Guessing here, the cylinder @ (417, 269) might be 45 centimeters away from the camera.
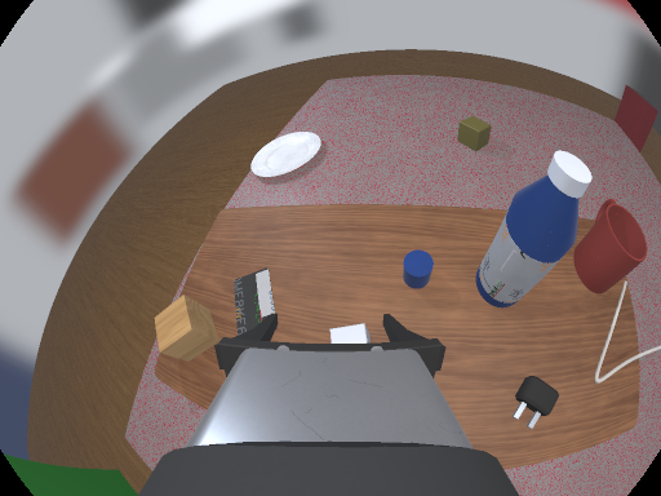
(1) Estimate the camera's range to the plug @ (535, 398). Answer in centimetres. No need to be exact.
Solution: 13
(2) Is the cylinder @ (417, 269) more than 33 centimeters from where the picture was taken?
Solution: No
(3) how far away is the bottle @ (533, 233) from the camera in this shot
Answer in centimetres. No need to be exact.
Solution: 12
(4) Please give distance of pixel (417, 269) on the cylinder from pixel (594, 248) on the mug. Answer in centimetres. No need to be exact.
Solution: 22
